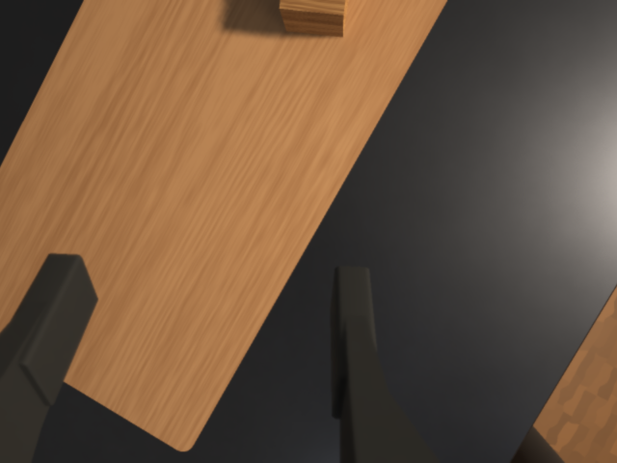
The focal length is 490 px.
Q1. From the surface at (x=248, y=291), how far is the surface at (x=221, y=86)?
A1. I'd say 15.2 centimeters.

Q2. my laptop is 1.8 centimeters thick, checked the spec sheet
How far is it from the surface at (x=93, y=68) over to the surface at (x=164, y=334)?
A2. That's roughly 20.6 centimeters.

